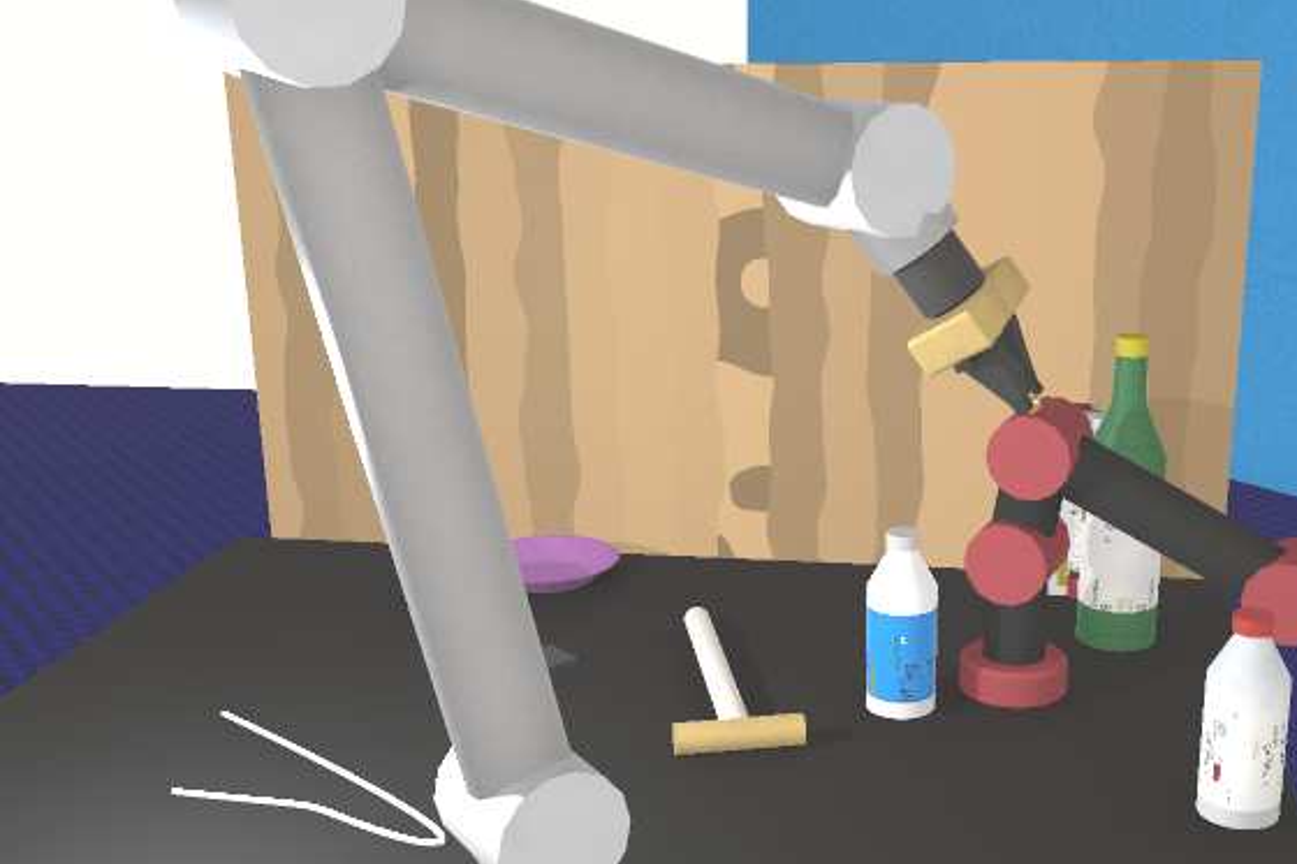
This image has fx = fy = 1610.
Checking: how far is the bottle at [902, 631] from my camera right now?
Roughly 1.39 metres.
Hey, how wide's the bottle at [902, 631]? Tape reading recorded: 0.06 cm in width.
Roughly 0.06 metres. The 0.06 cm figure must have the wrong number or unit.
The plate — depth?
Roughly 1.81 metres.
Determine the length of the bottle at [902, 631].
Roughly 0.17 metres.
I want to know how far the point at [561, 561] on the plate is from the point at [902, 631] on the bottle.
Roughly 0.55 metres.
